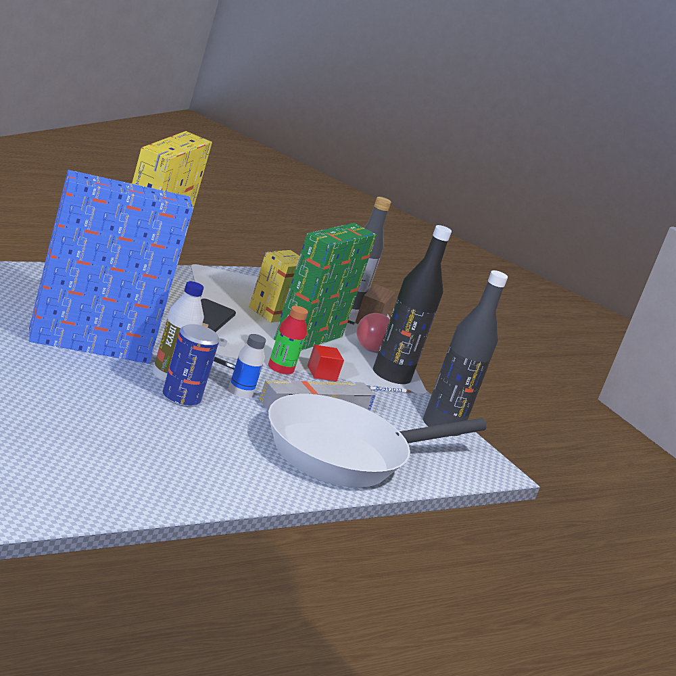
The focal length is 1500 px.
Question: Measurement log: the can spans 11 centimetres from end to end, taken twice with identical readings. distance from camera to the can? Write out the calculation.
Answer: Physical size ≈ 11.0 cm (as stated)
Opposite edges: (179, 405), (202, 326)
Size in pixels = sqrt((202 - 179)^2 + (405 - 326)^2) = 82 px
Distance from the camera = focal length * physical size / size in pixels = 1500 * 11.0 / 82 = 201.2 cm
